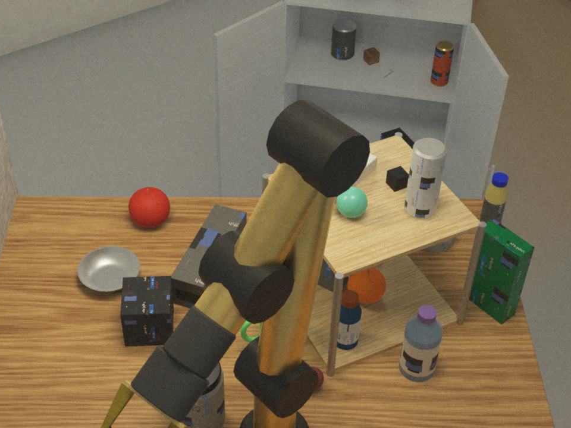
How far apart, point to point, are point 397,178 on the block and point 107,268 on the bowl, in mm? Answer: About 589 mm
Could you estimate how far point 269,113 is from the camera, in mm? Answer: About 2912 mm
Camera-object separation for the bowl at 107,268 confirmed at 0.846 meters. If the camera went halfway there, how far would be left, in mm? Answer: 423 mm
